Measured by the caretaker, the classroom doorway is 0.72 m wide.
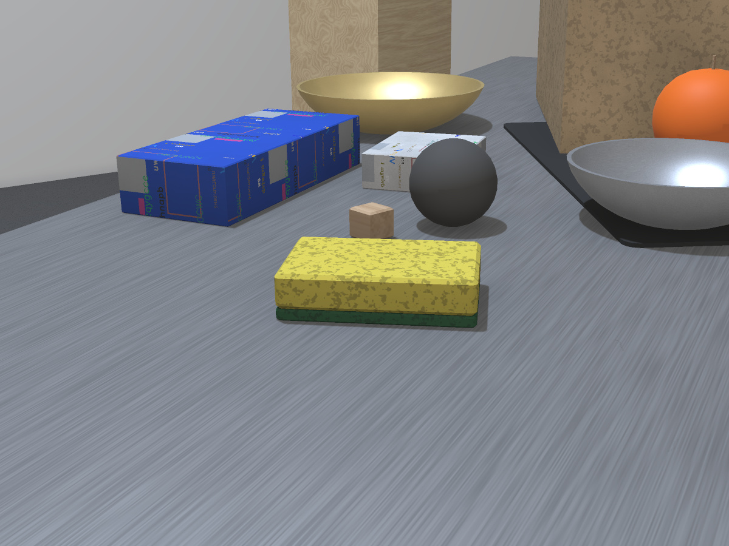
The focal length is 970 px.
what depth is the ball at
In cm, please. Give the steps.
Actual span ≈ 5.5 cm
Edges: (409, 182), (497, 182)
Span in the image = 497 − 409 = 88 px
Depth = focal length × actual span / span in the image = 970 × 5.5 / 88 = 60.6 cm
